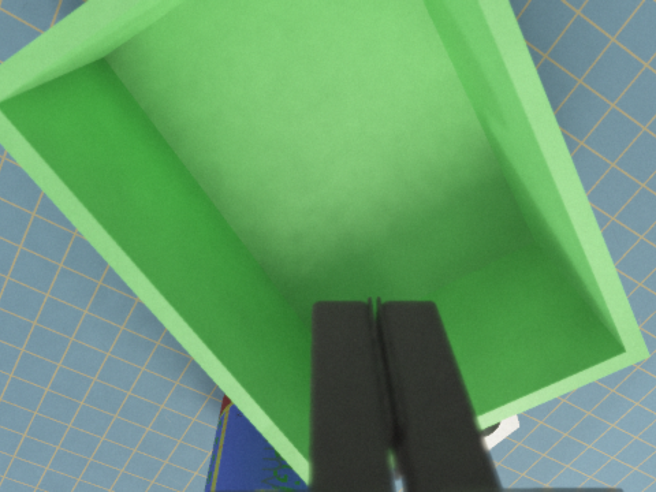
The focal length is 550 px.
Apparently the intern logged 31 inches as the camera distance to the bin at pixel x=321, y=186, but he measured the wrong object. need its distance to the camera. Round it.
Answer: Around 9 inches.
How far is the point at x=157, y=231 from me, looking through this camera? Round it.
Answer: Around 7 inches.
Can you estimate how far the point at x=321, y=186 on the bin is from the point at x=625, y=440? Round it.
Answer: Around 9 inches.
